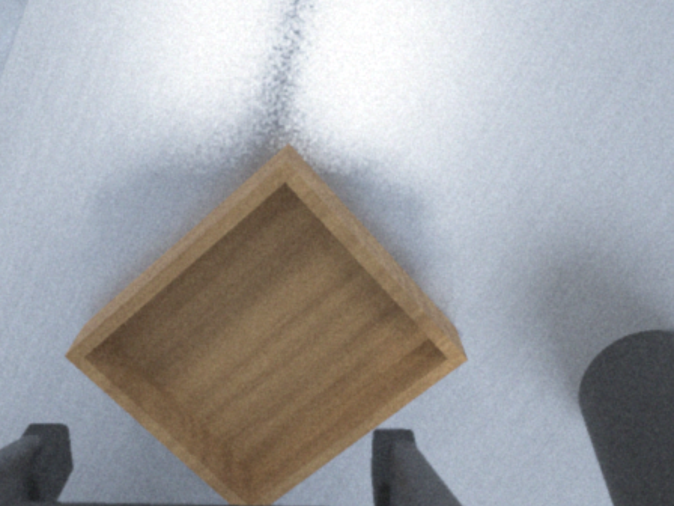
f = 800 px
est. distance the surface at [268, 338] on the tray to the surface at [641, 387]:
14 centimetres
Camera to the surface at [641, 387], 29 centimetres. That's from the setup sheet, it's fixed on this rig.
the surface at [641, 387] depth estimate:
29 centimetres
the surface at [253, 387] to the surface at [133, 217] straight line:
9 centimetres
